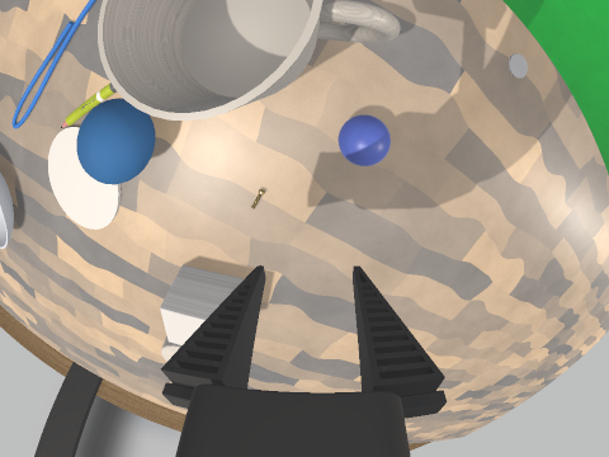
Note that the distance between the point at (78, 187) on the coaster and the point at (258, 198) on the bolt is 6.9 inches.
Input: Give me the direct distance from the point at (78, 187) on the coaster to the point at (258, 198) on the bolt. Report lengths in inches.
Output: 6.9 inches.
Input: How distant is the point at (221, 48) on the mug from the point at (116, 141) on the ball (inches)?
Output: 3.3 inches.
